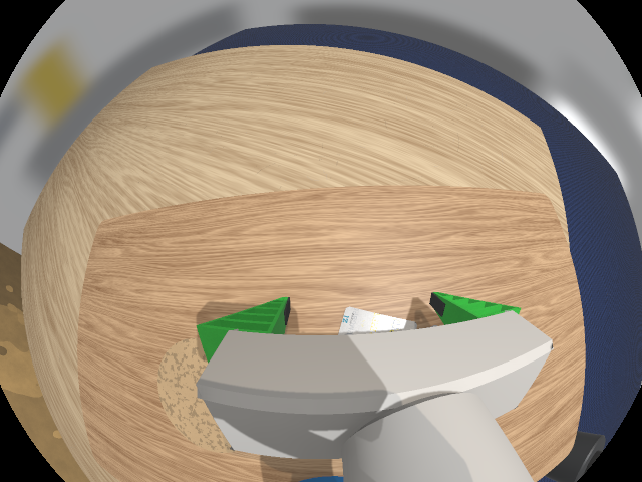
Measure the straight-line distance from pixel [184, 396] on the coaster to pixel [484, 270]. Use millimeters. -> 268 mm
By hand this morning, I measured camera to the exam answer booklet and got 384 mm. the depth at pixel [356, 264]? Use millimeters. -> 160 mm
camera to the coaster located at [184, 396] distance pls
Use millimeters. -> 119 mm
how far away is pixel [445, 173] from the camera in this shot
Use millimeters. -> 193 mm
